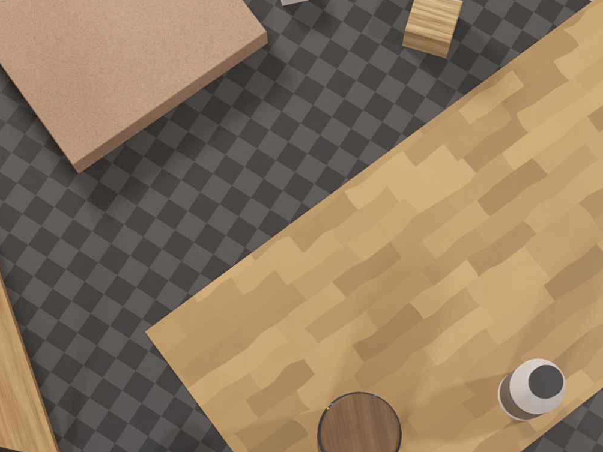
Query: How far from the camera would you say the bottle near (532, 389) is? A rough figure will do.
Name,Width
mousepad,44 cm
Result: 126 cm
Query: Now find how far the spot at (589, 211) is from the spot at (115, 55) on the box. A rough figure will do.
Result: 52 cm
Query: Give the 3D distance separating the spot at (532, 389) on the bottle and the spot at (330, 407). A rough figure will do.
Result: 18 cm
